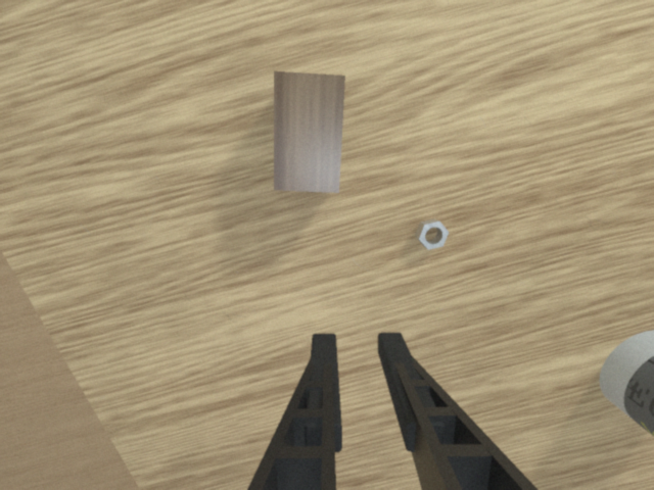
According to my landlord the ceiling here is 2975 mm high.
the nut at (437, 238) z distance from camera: 152 mm
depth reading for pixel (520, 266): 161 mm
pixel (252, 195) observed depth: 145 mm
